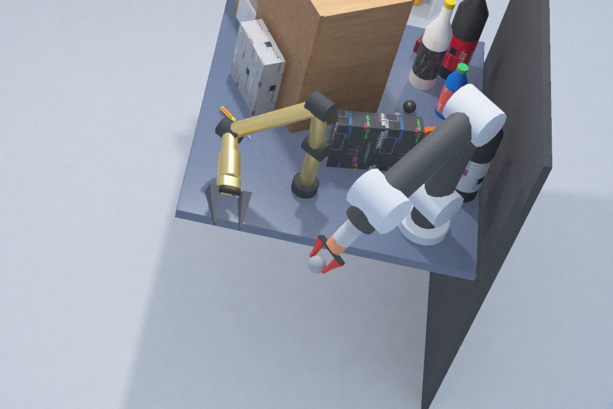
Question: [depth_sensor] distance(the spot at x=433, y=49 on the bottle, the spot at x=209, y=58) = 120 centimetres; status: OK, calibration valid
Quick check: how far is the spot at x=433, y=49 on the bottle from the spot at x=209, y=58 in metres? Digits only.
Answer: 1.2

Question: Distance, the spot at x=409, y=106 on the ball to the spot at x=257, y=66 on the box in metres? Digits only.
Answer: 0.47

